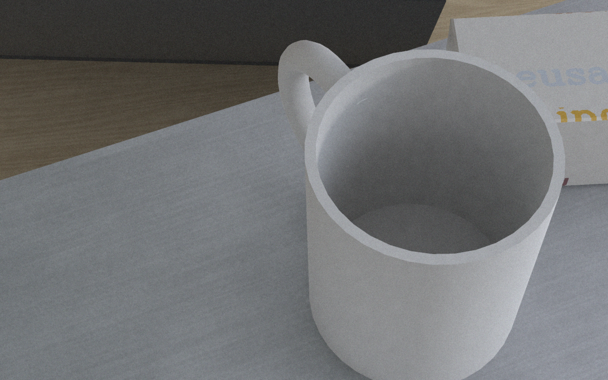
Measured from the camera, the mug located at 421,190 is 35 cm away.
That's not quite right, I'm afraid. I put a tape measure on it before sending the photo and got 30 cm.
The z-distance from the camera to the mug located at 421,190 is 30 cm.
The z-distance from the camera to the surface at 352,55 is 57 cm.
